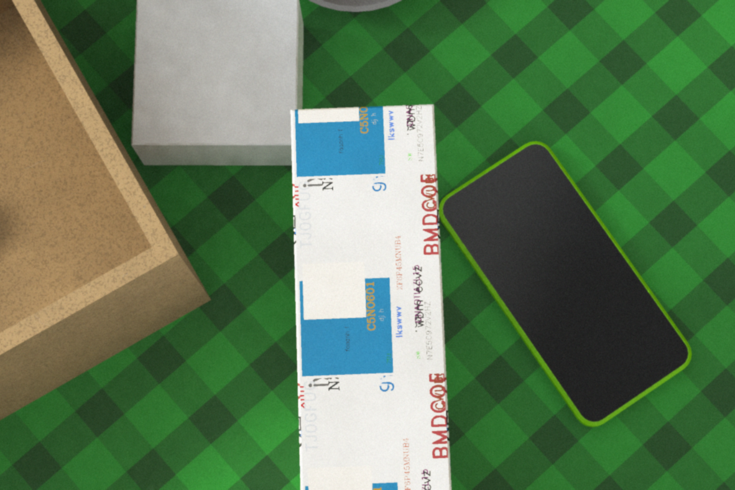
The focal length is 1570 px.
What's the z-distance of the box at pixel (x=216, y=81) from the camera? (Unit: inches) It's 31 inches away.
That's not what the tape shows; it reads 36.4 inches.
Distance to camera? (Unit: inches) Using the given value, 36.4 inches.
